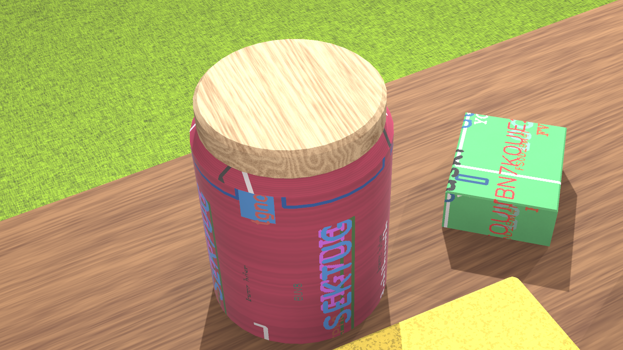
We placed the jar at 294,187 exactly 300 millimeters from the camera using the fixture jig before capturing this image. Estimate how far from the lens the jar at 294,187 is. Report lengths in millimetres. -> 300 millimeters.
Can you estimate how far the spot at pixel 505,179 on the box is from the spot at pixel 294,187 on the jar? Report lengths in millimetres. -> 143 millimeters.
